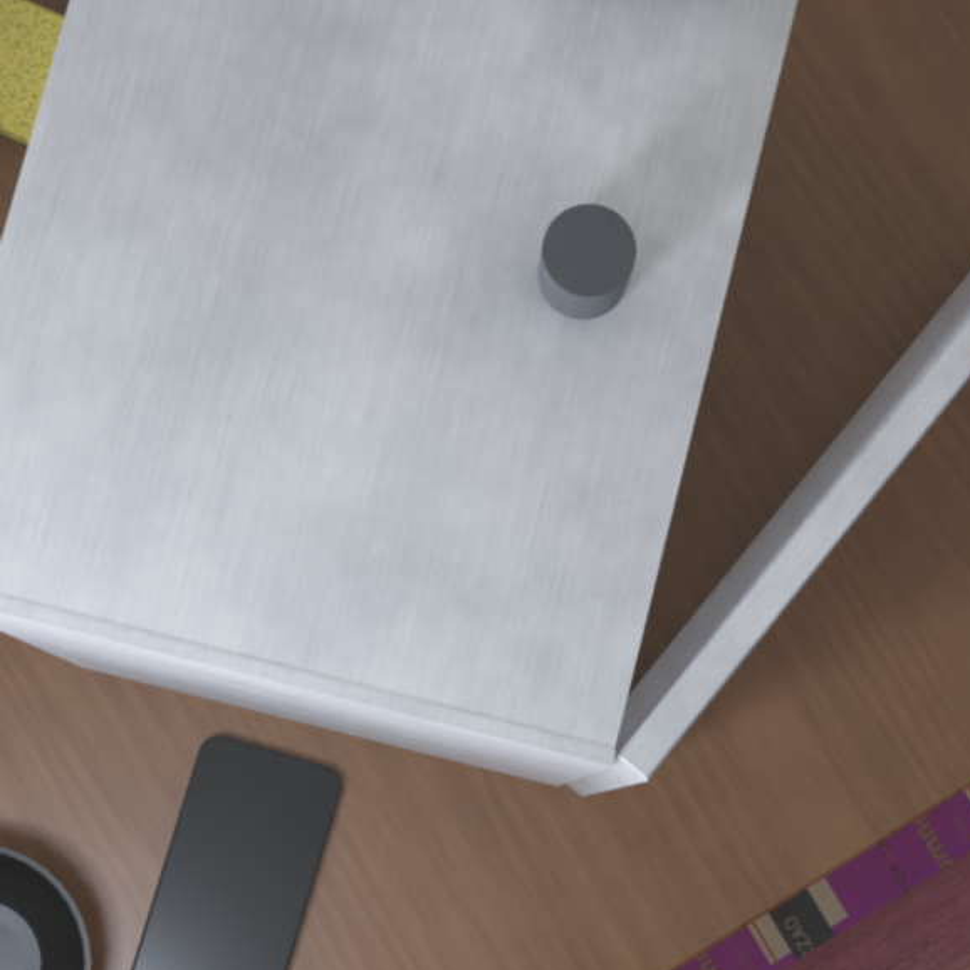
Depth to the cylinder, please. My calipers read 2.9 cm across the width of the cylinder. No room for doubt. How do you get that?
Real span ≈ 2.9 cm, as given
Opposite edges: (542, 247), (630, 276)
Apparent span = √((630 - 542)² + (276 - 247)²) = 93 px
Focal length ≈ 3360 px
Distance from the camera = focal length · real span / apparent span = 3360 · 2.9 / 93 = 104.8 cm
